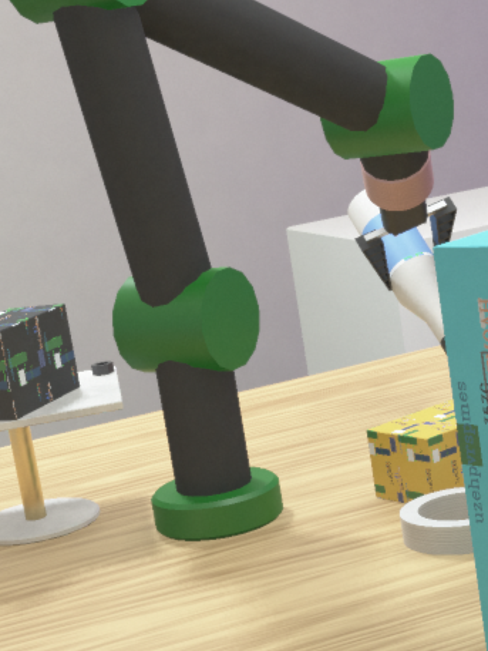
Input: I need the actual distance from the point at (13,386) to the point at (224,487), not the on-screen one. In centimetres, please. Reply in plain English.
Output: 21.2 cm or so.
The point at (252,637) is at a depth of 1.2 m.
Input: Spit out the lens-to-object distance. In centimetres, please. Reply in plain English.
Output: From what you told me, 120 cm.
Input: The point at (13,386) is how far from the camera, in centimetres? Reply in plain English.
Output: 148.3 cm from the camera.
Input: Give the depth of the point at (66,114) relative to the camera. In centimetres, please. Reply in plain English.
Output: That's 419.7 cm.
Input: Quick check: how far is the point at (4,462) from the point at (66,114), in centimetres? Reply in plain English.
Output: Straight line: 242.6 cm.
